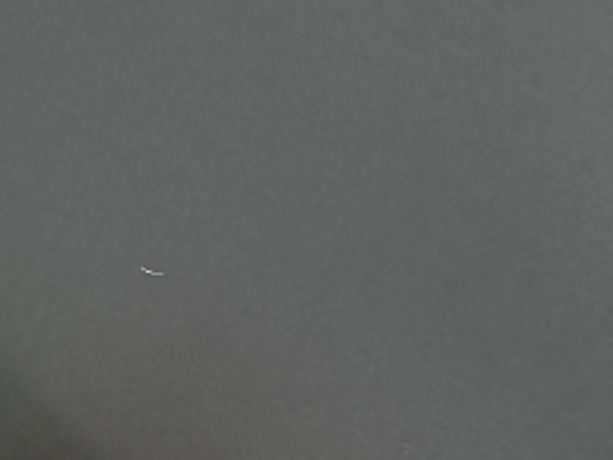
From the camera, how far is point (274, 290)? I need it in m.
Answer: 0.212 m
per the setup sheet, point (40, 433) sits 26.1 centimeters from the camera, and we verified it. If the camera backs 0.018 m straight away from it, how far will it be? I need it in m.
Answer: 0.279 m
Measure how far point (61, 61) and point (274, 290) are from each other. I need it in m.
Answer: 0.066 m
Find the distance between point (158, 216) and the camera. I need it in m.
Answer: 0.234 m
